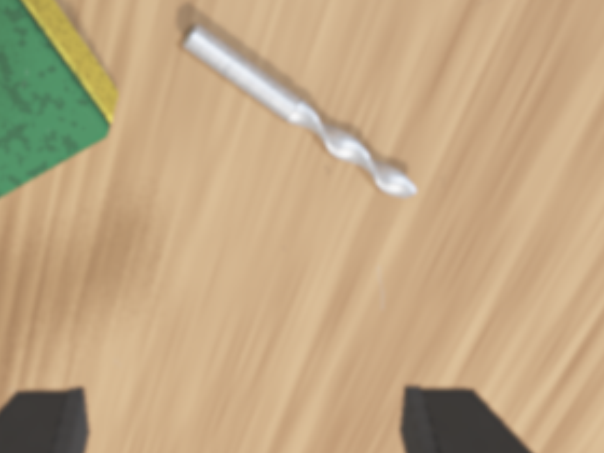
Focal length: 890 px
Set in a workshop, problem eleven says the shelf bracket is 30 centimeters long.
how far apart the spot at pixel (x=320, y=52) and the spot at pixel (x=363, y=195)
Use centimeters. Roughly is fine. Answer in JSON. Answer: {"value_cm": 5}
